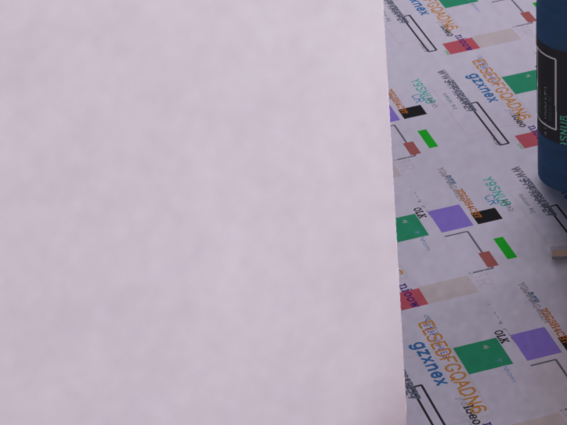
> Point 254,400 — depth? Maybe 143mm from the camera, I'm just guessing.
Around 1035mm
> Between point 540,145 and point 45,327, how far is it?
Around 613mm
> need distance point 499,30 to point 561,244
Around 316mm
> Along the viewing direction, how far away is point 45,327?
Around 902mm
